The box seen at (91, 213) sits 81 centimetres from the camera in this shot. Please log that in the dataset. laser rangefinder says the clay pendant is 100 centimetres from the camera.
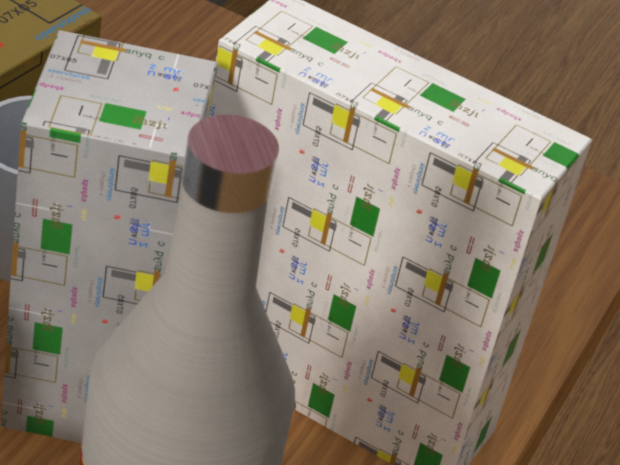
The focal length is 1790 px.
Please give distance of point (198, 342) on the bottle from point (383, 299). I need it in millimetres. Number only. 245
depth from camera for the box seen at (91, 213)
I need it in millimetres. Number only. 810
